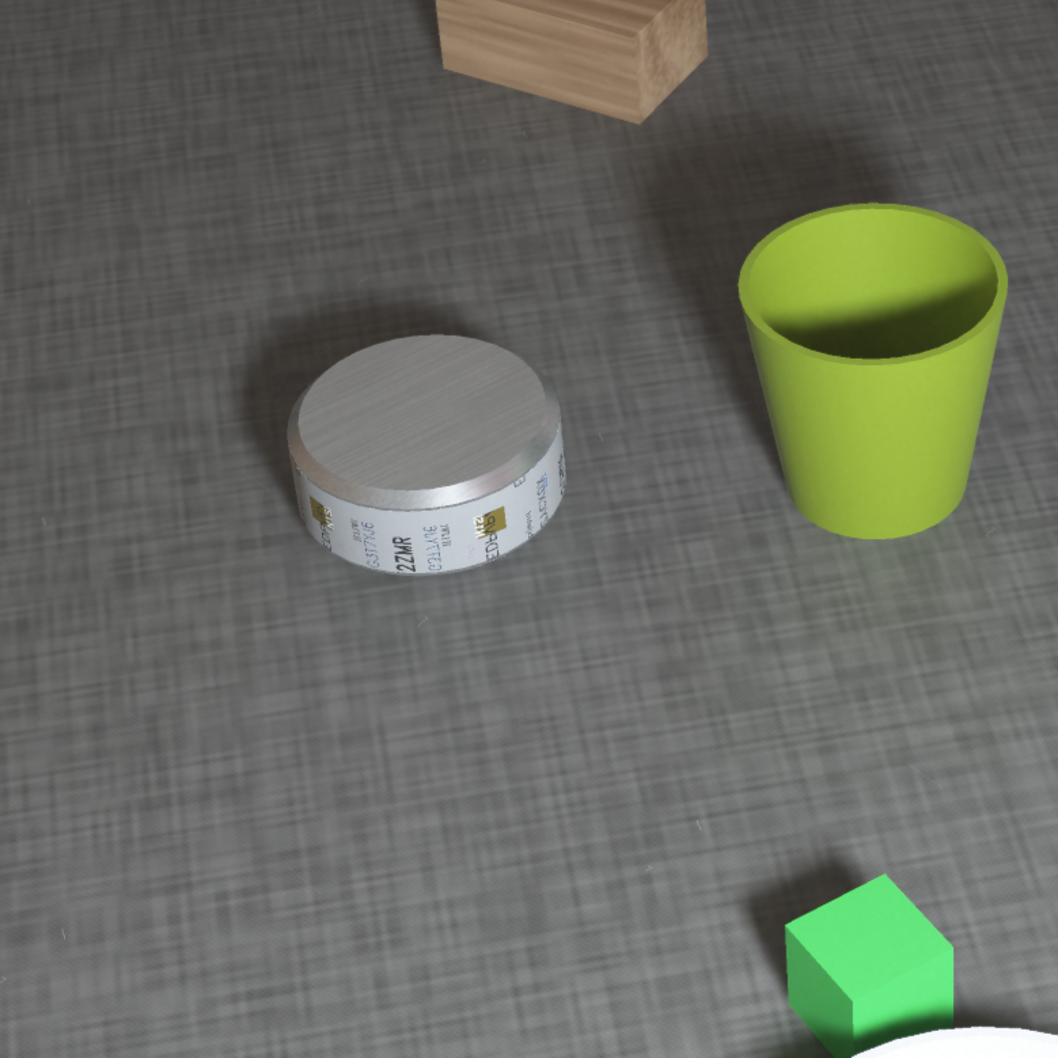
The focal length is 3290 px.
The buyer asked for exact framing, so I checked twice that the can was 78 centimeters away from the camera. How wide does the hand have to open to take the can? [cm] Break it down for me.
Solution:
Depth ~ 78.0 cm (as stated)
Edges: (293, 478), (561, 433)
Apparent size = sqrt((561 - 293)**2 + (478 - 433)**2) = 272 px
Real size = depth * apparent size / focal length = 78.0 * 272 / 3290 = 6.4 cm
